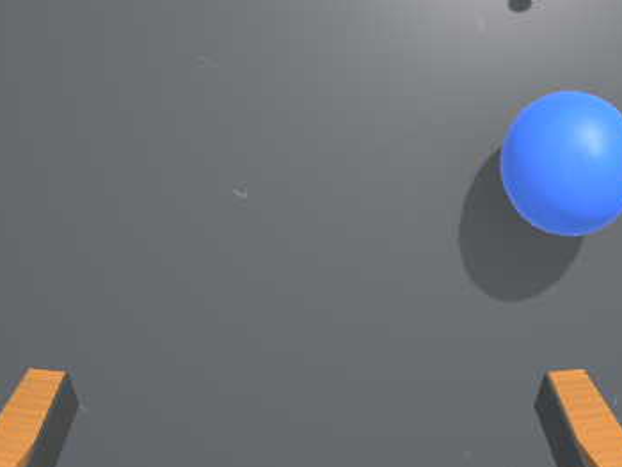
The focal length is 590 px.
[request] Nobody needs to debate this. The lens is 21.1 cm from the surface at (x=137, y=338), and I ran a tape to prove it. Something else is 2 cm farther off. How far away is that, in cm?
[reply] 23.1 cm
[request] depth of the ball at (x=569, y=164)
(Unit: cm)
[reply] approx. 15.4 cm
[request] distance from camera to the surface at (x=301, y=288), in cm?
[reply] approx. 20.6 cm
